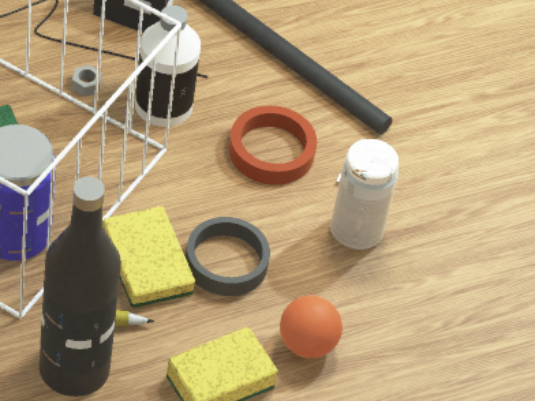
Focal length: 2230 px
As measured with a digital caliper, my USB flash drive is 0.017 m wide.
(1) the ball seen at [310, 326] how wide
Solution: ~0.06 m
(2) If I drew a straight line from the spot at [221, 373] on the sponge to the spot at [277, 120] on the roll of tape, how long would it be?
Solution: ~0.38 m
